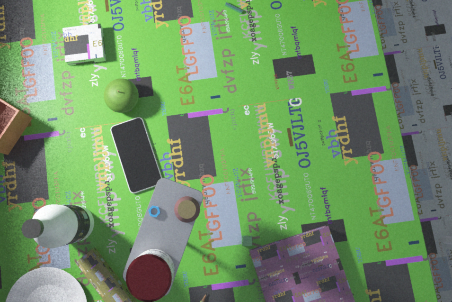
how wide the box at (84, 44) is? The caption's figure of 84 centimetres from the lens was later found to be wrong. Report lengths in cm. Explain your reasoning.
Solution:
Depth: about 112.9 cm
Endpoints: (64, 46), (104, 42)
Size in pixels = sqrt((104 - 64)^2 + (46 - 42)^2) = 40 px
Focal length: about 510 px
Actual size = depth * size in pixels / focal length = 112.9 * 40 / 510 = 8.9 cm
